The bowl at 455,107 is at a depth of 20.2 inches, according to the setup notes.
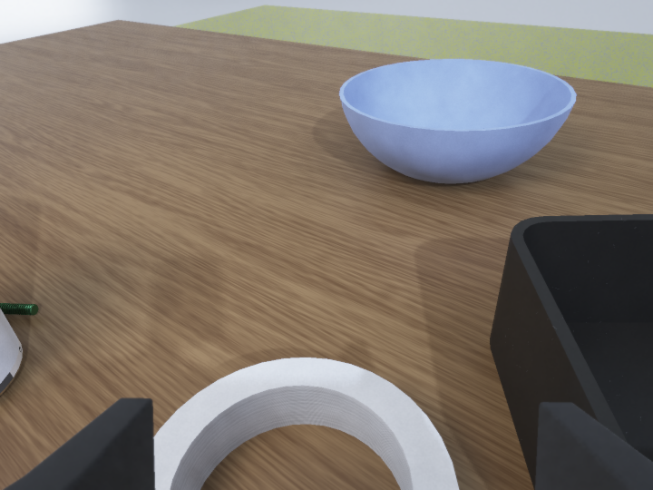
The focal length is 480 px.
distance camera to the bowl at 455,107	20.2 inches
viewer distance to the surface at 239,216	15.9 inches
